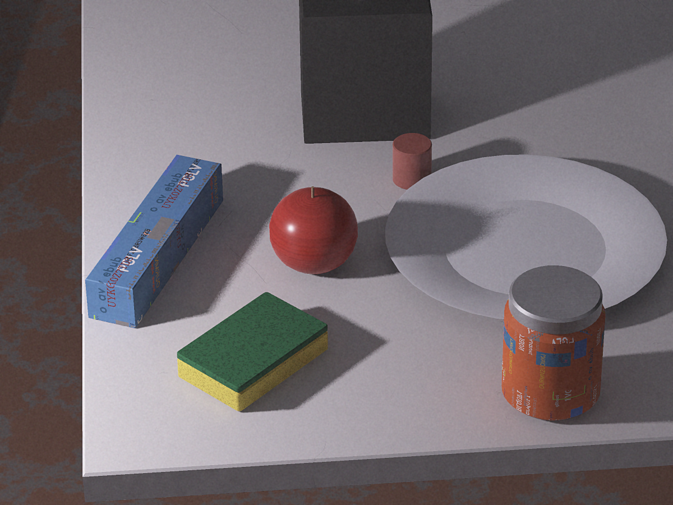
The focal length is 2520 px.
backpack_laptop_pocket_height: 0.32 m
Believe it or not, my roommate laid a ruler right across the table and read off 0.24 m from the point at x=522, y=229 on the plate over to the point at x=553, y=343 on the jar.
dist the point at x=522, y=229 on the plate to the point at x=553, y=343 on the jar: 0.24 m
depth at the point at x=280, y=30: 2.21 m
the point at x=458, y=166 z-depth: 2.02 m
